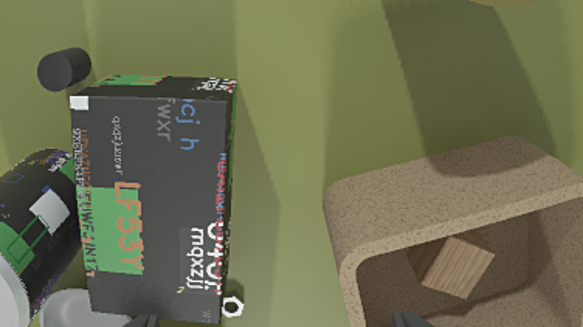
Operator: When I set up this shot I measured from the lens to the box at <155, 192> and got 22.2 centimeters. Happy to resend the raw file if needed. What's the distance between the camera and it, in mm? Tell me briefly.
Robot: The box at <155, 192> sits 222mm from the camera.
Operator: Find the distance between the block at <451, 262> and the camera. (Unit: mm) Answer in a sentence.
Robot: The camera sees the block at <451, 262> at a depth of 271mm.
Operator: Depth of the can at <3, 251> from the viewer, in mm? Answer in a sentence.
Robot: Relative to the camera, the can at <3, 251> sits at a depth of 173mm.
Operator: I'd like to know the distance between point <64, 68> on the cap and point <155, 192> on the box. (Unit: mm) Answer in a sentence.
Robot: The segment joining point <64, 68> on the cap and point <155, 192> on the box has a length of 88mm.
